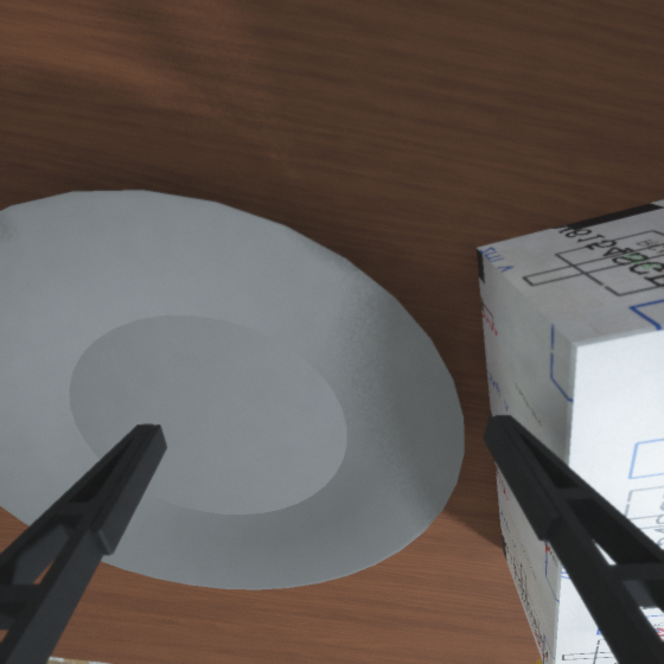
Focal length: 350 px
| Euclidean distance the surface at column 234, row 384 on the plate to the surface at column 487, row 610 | 11 inches |
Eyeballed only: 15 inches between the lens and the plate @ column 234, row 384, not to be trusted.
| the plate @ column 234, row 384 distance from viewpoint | 6 inches |
